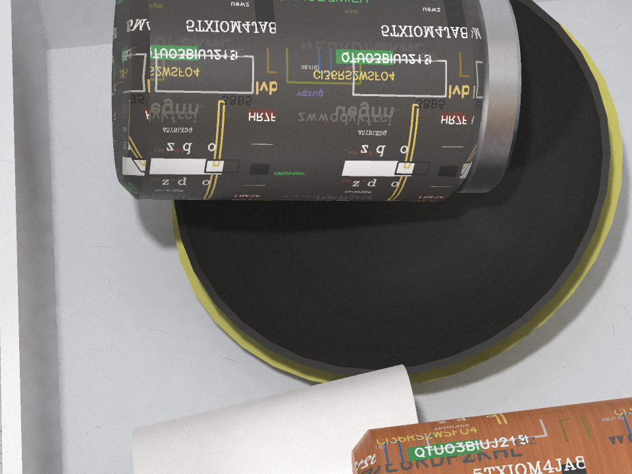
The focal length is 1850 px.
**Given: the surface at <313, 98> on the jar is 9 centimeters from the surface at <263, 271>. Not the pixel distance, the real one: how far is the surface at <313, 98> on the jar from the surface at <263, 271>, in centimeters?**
9 centimeters

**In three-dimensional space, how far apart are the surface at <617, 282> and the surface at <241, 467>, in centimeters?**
17.5 centimeters

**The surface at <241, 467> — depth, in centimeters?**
52.9 centimeters

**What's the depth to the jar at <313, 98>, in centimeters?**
55.3 centimeters

